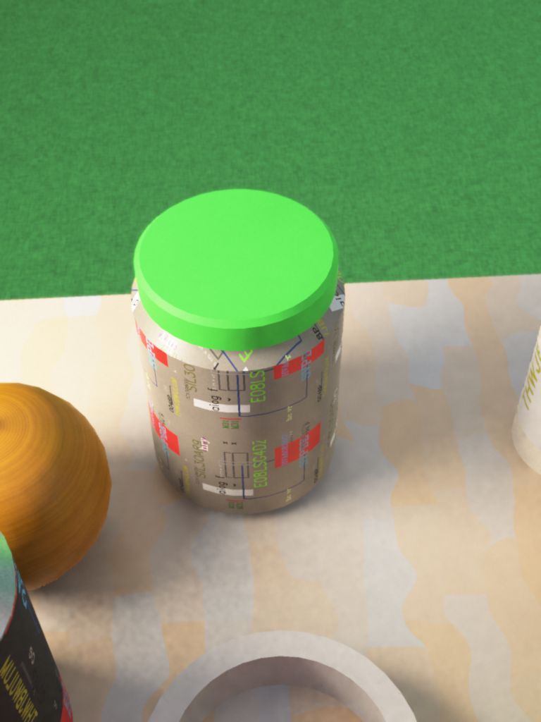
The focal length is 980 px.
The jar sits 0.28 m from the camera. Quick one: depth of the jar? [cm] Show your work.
Distance = 28.0 cm (as stated)
Answer: 28.0 cm
